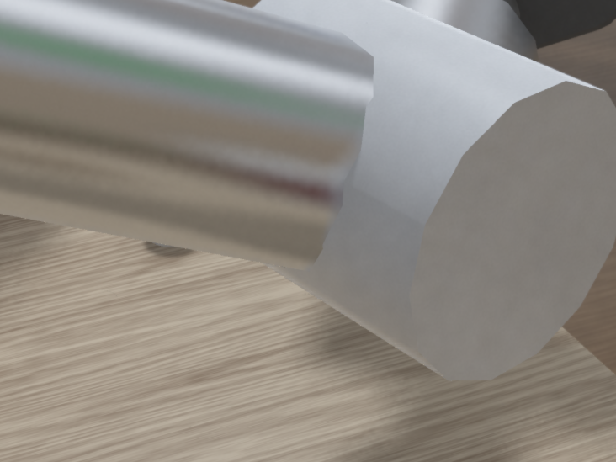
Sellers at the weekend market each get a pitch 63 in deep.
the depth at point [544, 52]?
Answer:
93 in
